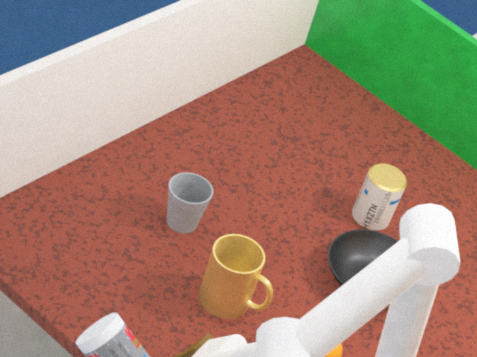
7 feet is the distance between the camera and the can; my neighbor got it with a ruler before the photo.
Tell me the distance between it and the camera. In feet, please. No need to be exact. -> The range from the camera to the can is 7 feet.
